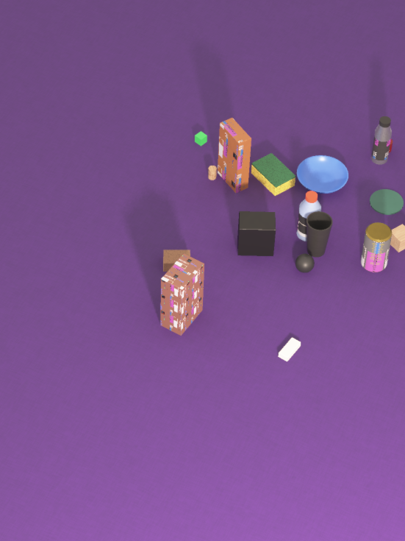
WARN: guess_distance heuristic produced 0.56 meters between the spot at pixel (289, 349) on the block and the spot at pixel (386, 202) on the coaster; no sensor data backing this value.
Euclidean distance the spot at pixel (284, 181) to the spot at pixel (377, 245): 0.36 meters.
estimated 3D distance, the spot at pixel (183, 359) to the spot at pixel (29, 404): 0.39 meters.
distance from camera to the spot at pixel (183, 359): 3.92 meters.
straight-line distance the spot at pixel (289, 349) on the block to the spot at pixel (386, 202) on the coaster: 0.58 meters.
